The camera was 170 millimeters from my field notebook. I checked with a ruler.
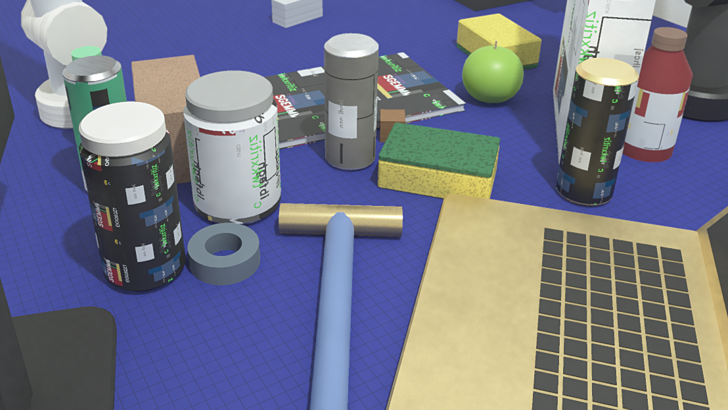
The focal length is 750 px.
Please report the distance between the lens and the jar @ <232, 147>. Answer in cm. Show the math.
Physical size ≈ 8.0 cm
Opposite edges: (188, 150), (278, 145)
Size in pixels = sqrt((278 - 188)^2 + (150 - 145)^2) = 90 px
Distance = focal length * physical size / size in pixels = 750 * 8.0 / 90 = 66.7 cm
